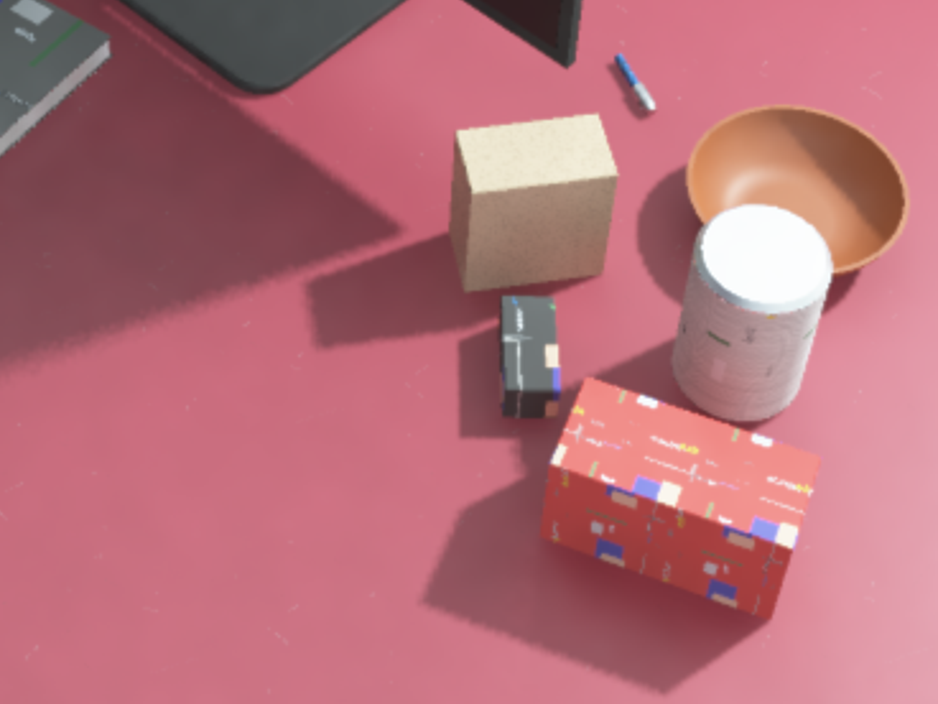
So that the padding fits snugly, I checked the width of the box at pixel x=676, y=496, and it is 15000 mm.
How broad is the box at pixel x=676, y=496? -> That 15000 mm doesn't fit this picture. I'd estimate 126 mm.
